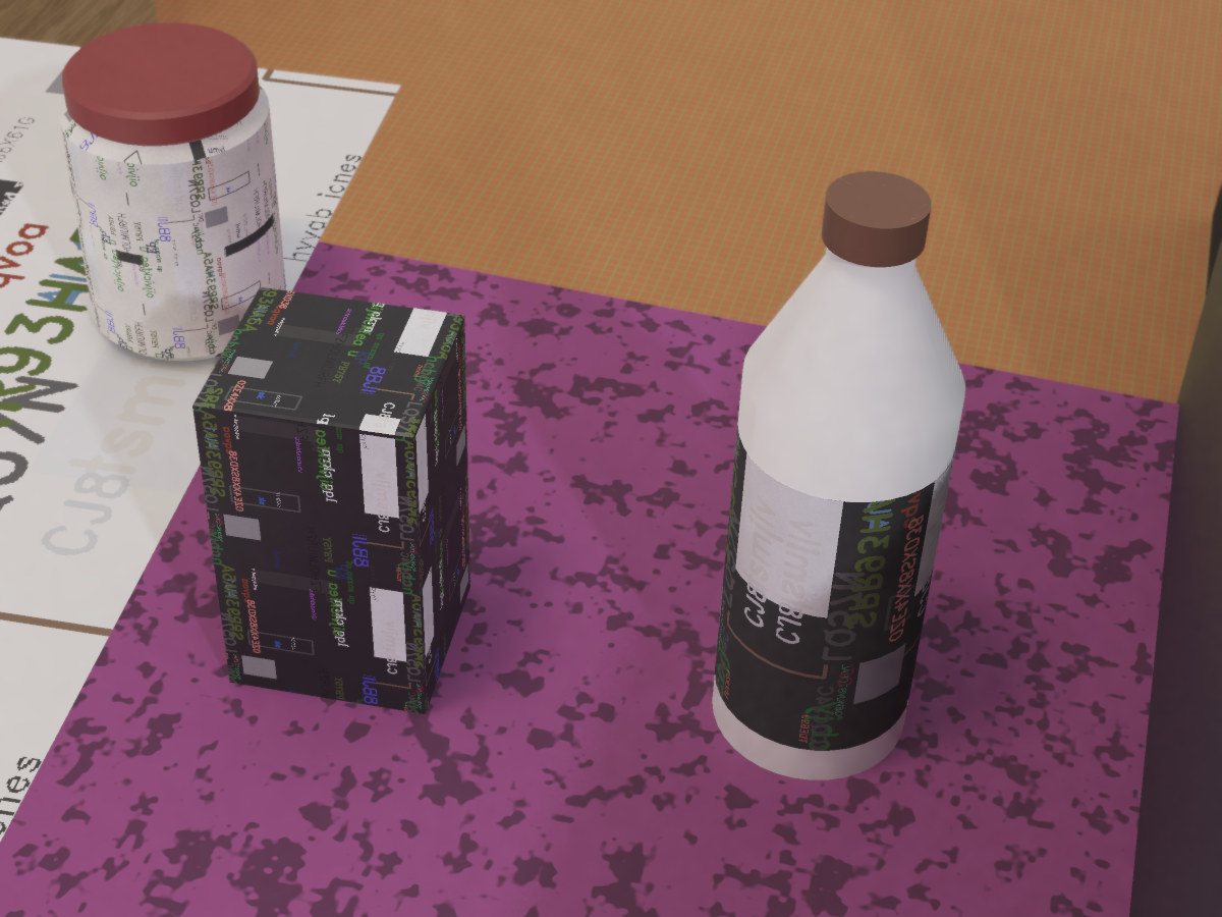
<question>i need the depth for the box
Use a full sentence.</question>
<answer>The depth of the box is 24.7 inches.</answer>
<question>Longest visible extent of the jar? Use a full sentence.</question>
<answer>The true length of the jar, not its pixel size, is 5.4 inches.</answer>
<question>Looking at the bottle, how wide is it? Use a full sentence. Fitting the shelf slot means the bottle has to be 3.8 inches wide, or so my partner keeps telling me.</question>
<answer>The span of the bottle from edge to edge is 2.6 inches.</answer>
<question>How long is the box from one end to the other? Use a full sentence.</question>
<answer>Along its longest axis, the box measures 5.5 inches.</answer>
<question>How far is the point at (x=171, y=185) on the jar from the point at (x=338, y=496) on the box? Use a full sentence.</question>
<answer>A string stretched from the point at (x=171, y=185) on the jar to the point at (x=338, y=496) on the box would measure 8.2 inches.</answer>
